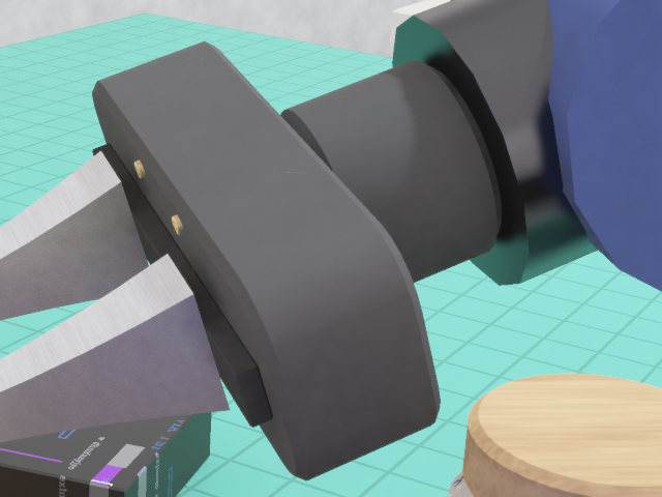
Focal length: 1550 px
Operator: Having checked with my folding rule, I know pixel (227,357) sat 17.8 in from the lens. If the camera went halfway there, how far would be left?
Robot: That would be 8.9 in.
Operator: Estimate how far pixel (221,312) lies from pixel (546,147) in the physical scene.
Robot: A string stretched from pixel (546,147) to pixel (221,312) would measure 4.6 in.
